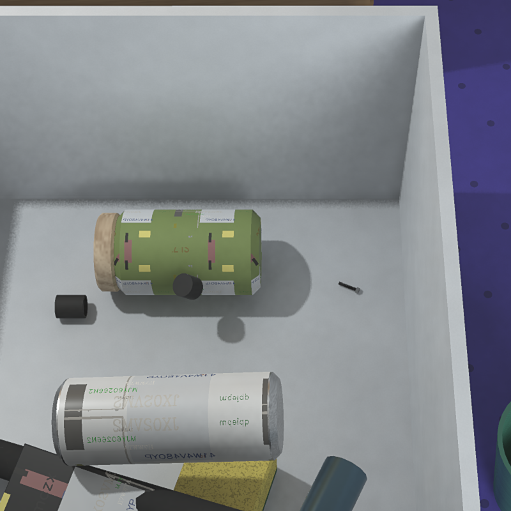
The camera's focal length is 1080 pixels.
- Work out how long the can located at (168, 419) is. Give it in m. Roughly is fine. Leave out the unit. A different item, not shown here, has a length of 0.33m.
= 0.14
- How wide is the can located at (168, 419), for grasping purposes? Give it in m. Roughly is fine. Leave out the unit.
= 0.05
